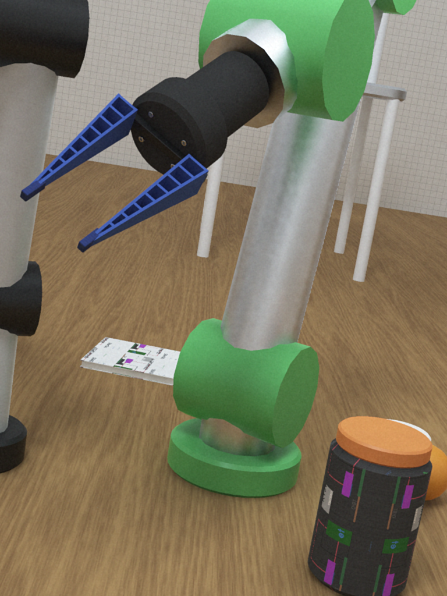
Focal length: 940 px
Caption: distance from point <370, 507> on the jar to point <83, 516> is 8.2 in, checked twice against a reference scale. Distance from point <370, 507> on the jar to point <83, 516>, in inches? 8.2 in
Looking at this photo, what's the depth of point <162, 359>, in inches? 41.3 in
